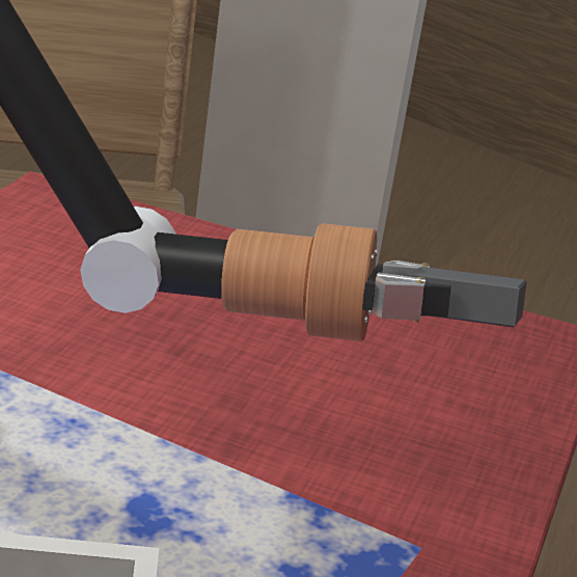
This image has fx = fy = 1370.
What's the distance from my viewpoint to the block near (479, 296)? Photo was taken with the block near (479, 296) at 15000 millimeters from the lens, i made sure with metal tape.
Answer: 15000 millimeters can't be right. It looks like about 900 millimeters.
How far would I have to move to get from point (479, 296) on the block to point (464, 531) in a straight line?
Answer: 200 millimeters
